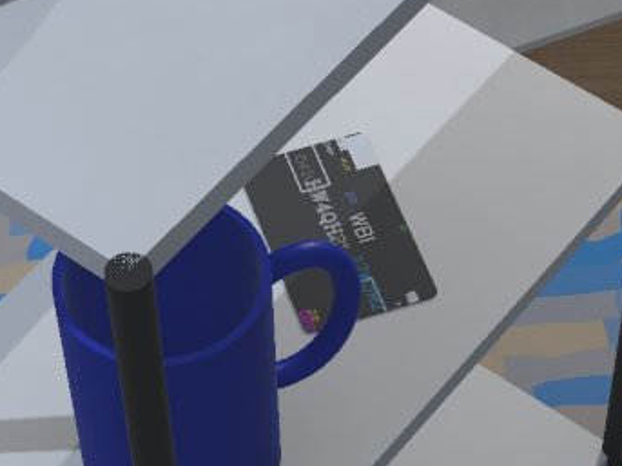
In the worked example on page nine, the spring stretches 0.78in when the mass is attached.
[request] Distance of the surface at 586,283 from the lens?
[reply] 48.4in
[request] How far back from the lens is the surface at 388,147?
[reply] 38in
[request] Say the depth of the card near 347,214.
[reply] 37.2in
